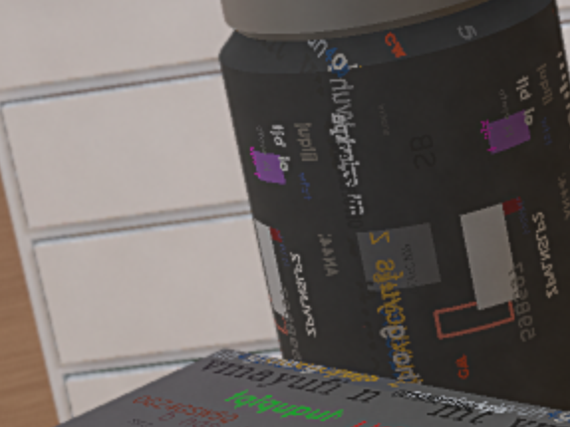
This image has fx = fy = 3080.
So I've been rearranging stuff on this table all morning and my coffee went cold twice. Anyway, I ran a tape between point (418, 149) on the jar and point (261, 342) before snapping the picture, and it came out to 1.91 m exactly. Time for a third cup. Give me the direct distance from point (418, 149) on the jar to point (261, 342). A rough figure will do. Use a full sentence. The distance from point (418, 149) on the jar to point (261, 342) is 1.91 m.
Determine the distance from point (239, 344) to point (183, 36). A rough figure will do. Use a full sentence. Taking depth into account, point (239, 344) and point (183, 36) are 0.26 m apart.
